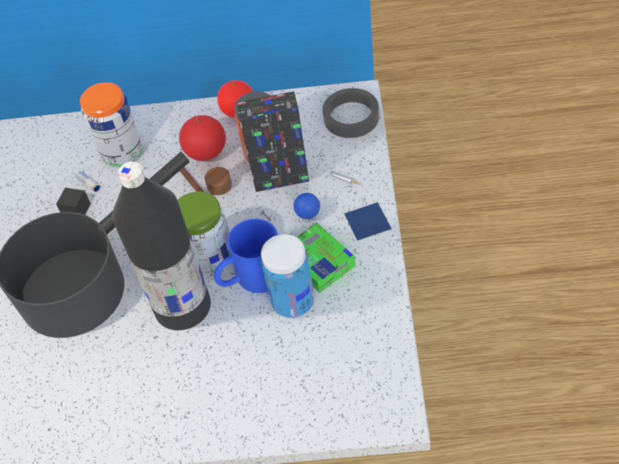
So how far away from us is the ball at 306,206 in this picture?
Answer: 1.4 meters
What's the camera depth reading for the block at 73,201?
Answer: 1.45 meters
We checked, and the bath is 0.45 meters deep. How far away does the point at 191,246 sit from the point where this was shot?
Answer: 1.23 meters
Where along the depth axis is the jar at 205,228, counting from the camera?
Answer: 1.3 meters
